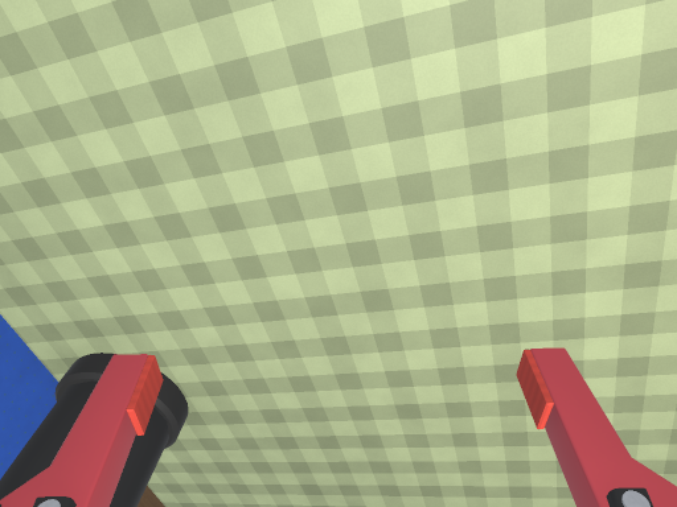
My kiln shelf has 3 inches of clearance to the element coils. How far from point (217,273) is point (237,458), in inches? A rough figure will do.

7 inches.

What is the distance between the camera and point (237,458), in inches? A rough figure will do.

15 inches.

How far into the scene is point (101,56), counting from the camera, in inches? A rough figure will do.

8 inches.

